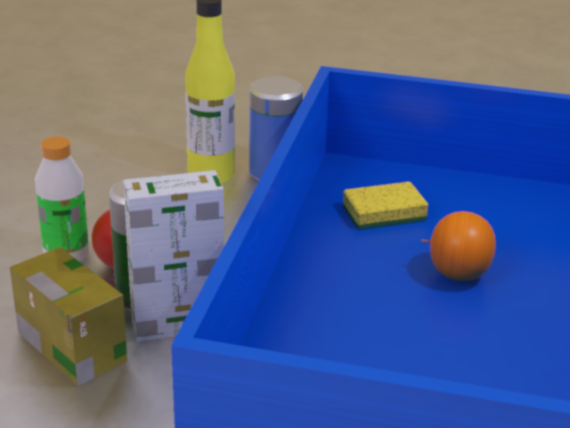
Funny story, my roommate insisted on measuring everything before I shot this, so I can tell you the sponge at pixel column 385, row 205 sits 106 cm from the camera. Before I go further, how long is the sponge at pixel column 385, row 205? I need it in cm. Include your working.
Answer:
Distance from the camera ~ 106.0 cm (as stated)
Opposite edges: (346, 210), (425, 200)
Size in pixels = sqrt((425 - 346)**2 + (210 - 200)**2) = 80 px
Focal length ~ 1050 px
Real size = distance from the camera * size in pixels / focal length = 106.0 * 80 / 1050 = 8.1 cm
